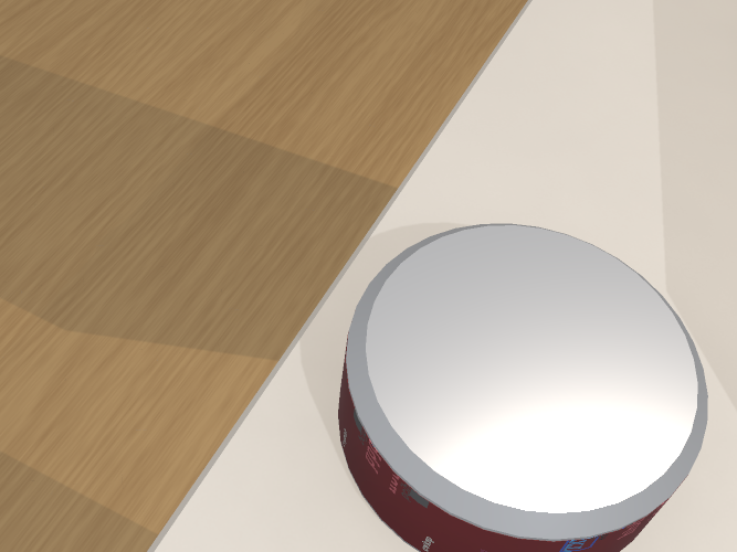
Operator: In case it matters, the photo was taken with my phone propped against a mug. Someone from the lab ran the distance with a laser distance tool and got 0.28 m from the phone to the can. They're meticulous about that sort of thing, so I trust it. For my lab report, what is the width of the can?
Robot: 0.114 m wide.
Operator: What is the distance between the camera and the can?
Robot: The stated value is 0.28 m.
